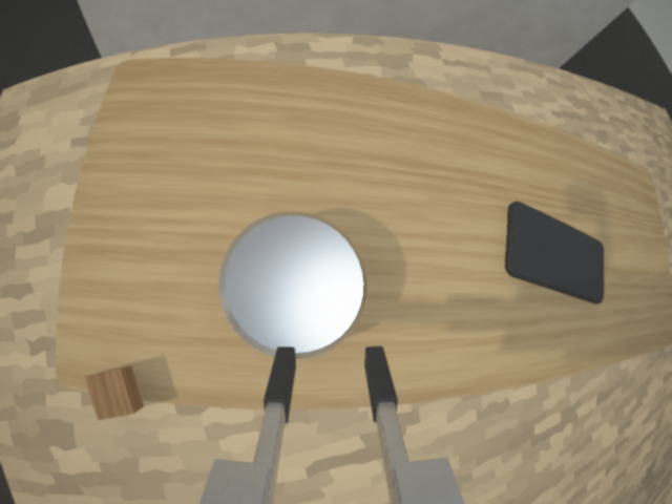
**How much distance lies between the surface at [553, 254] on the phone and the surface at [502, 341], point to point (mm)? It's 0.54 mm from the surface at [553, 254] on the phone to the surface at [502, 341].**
Roughly 96 mm. The 0.54 mm figure must have the wrong number or unit.

